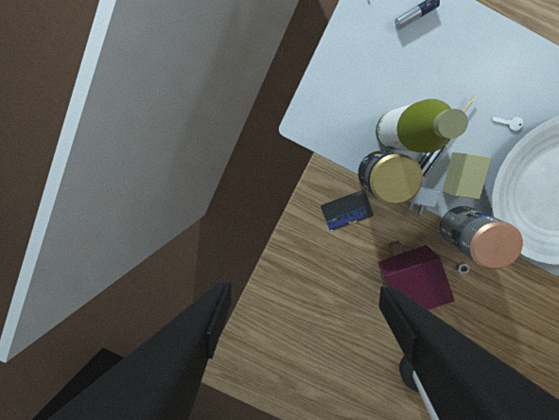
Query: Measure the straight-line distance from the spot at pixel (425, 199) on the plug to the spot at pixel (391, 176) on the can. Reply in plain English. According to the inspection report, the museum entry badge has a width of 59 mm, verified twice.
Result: roughly 121 mm
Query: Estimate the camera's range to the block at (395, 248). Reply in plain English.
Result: Maybe 528 mm.
